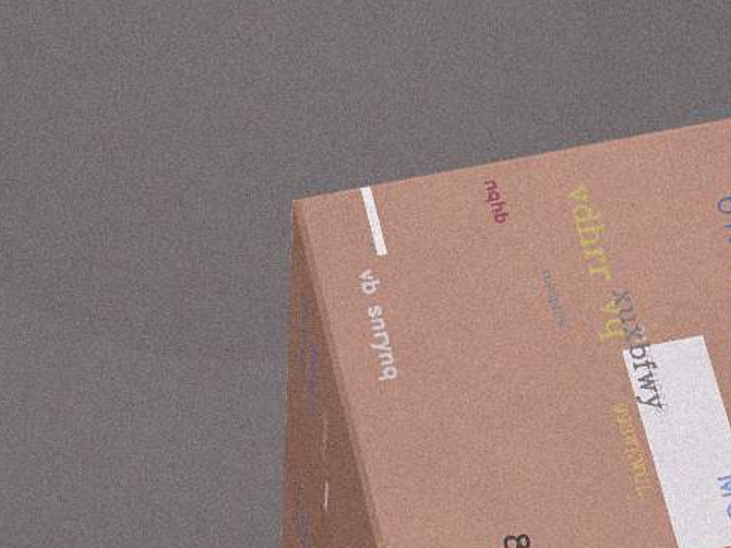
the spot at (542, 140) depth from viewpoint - 0.56 meters
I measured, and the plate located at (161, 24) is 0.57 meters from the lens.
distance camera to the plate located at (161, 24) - 0.57 meters
